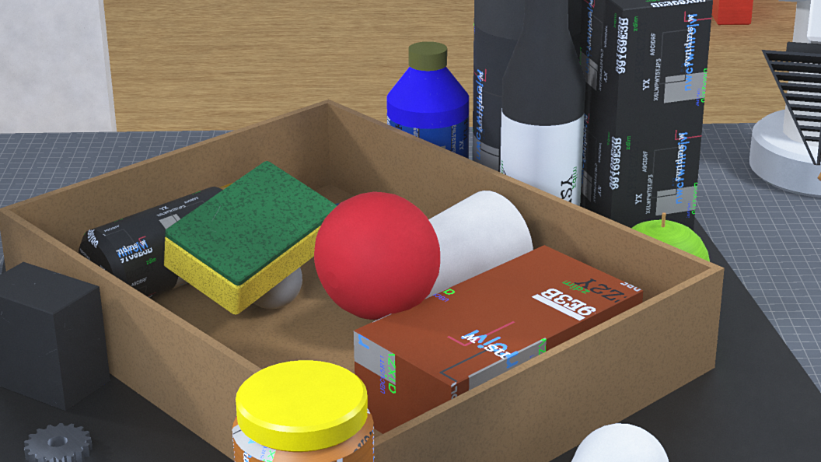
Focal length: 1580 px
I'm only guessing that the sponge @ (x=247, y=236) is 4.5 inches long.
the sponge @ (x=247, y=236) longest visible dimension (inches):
4.3
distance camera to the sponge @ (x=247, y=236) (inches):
41.9
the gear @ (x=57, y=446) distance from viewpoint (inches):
38
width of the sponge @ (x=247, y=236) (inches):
2.9
